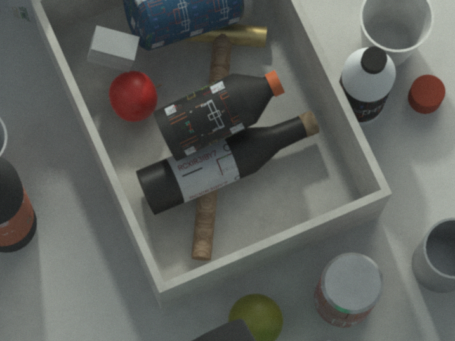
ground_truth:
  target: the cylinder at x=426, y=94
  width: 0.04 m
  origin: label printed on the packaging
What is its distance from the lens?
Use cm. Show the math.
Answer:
Actual span ≈ 4.0 cm, as given
Edges: (411, 86), (441, 101)
Span in pixels = √((441 − 411)² + (101 − 86)²) = 34 px
Focal length ≈ 1460 px
Distance = focal length × actual span ÷ span in pixels = 1460 × 4.0 ÷ 34 = 171.8 cm
